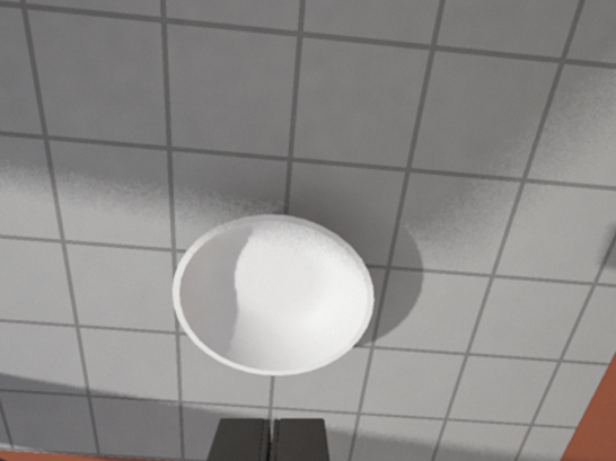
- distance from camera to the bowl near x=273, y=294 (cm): 25.4
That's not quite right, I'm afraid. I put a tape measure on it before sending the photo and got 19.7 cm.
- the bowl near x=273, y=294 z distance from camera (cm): 19.7
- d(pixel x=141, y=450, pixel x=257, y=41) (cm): 20.2
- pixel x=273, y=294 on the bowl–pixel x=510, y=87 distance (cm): 11.2
